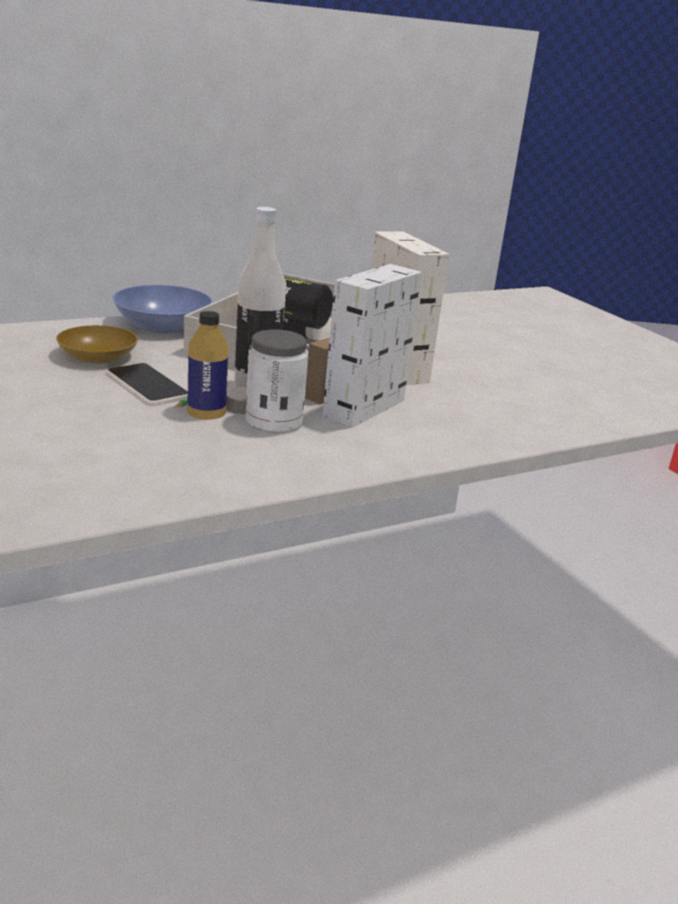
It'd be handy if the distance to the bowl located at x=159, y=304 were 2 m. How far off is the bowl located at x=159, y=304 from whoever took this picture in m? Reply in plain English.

1.79 m from the camera.

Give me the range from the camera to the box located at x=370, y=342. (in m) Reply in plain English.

I'd estimate 1.35 m.

